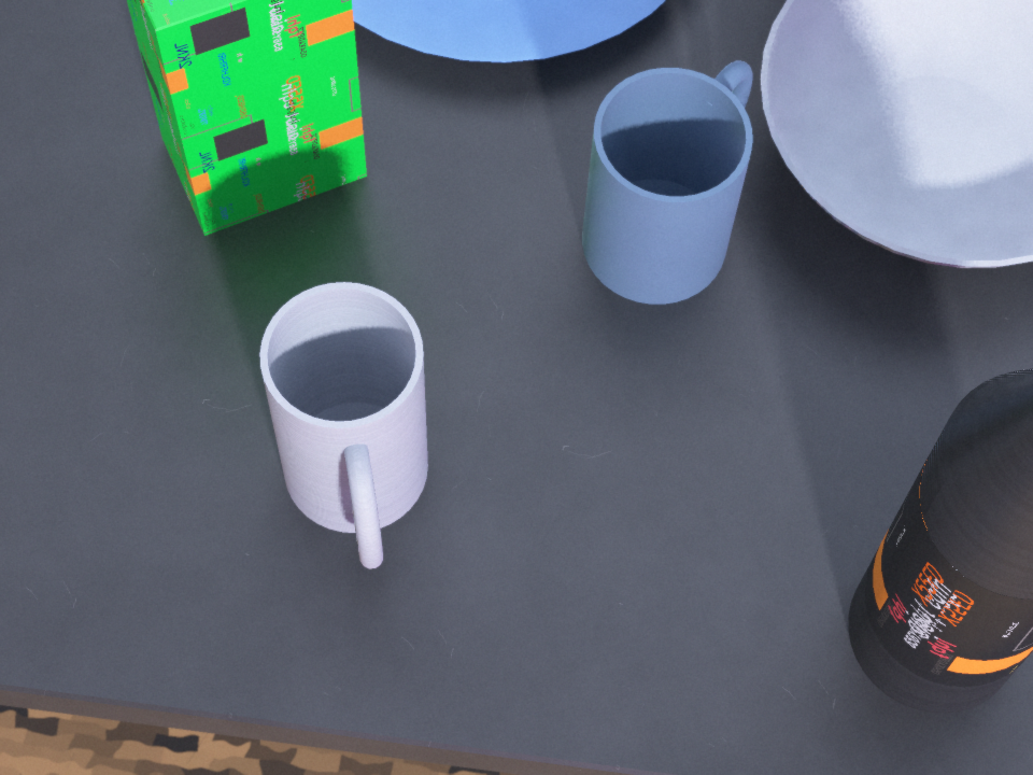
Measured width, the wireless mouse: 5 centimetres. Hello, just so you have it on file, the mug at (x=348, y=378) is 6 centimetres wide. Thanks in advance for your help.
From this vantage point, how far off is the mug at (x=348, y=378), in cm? ~82.7cm
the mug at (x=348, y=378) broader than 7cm no
